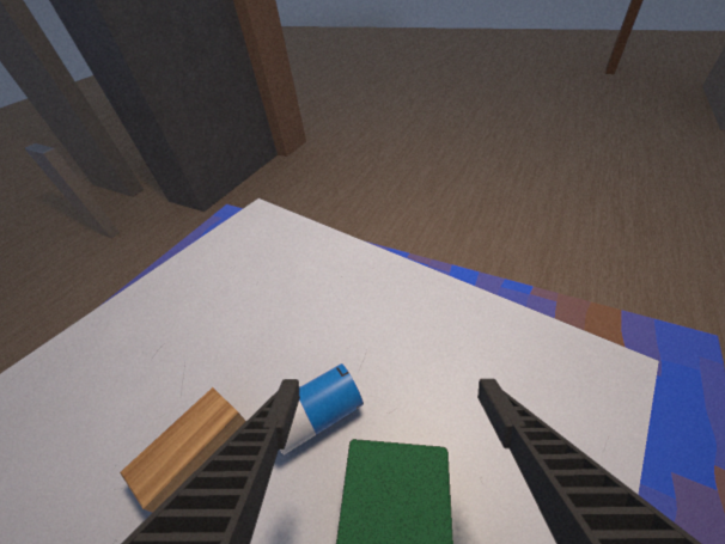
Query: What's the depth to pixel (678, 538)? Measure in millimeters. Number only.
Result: 80
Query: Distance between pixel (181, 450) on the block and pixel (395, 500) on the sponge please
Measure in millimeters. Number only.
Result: 141
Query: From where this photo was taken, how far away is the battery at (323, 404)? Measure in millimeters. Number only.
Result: 226
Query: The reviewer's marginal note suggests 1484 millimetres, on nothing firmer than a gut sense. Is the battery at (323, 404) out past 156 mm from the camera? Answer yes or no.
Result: Yes.
